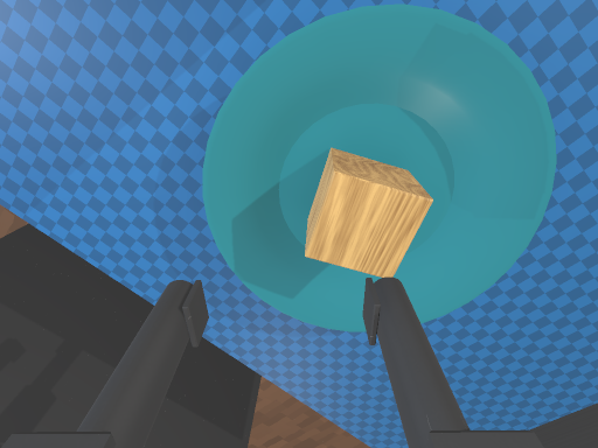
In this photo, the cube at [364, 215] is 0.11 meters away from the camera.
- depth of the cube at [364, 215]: 0.11 meters
